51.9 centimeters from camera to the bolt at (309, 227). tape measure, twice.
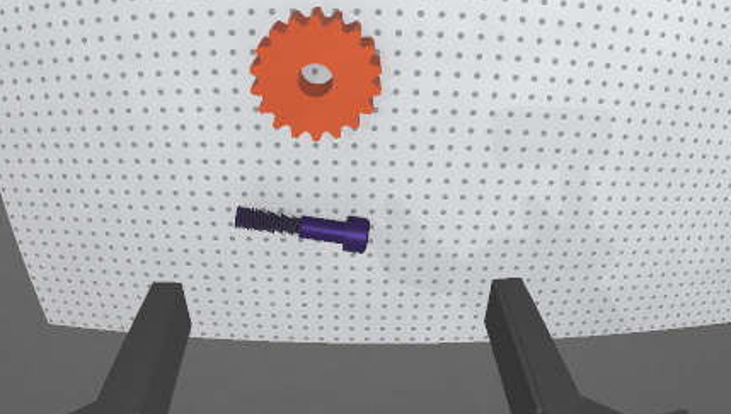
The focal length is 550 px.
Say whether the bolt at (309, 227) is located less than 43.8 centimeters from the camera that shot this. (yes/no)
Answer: no
